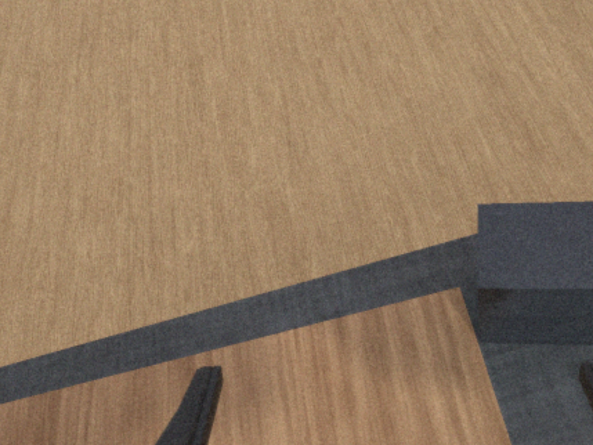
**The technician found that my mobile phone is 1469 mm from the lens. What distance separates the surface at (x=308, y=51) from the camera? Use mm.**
1384

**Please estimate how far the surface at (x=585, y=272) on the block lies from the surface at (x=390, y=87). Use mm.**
1133

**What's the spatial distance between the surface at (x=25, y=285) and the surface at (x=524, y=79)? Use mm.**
975

